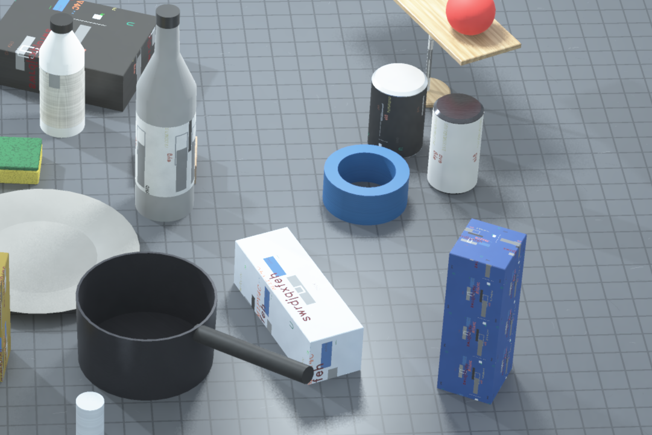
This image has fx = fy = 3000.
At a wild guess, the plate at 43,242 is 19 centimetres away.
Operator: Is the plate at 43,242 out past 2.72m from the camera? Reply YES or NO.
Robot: YES
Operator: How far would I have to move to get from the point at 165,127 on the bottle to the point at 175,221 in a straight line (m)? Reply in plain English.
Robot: A straight line from the point at 165,127 on the bottle to the point at 175,221 would be 0.15m long.
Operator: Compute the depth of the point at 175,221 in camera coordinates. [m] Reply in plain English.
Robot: Seen from the camera, the point at 175,221 lies at a depth of 3.86m.
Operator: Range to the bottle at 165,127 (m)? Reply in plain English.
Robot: The bottle at 165,127 sits 3.77m from the camera.
